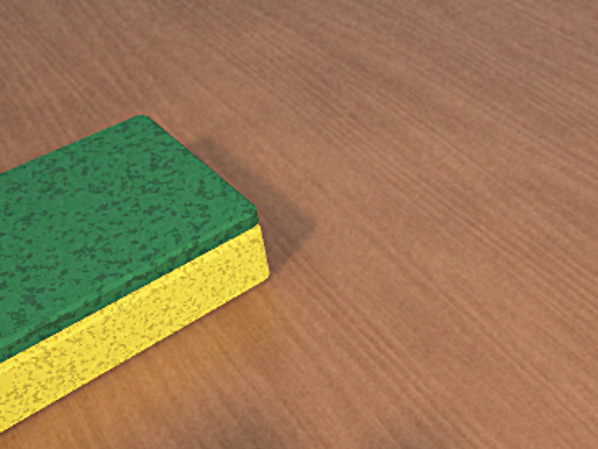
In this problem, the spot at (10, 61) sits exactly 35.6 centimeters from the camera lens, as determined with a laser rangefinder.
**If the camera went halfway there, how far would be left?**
17.8 centimeters.

